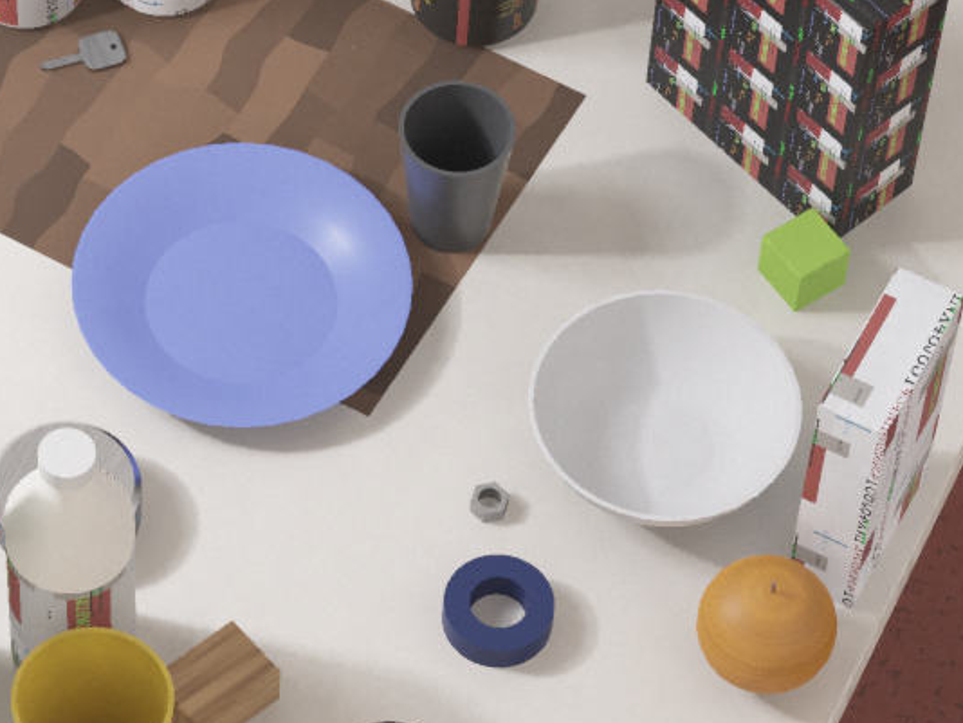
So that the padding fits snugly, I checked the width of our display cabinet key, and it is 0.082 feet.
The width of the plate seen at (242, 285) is 0.6 feet.
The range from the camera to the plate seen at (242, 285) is 10 feet.
